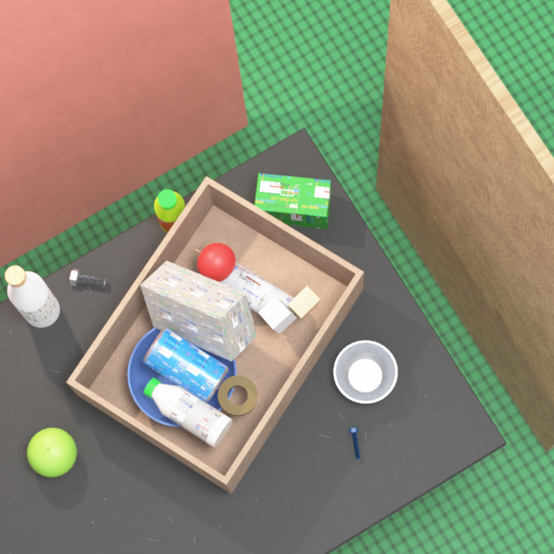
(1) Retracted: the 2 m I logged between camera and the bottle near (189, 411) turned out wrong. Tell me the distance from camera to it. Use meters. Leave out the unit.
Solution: 2.5
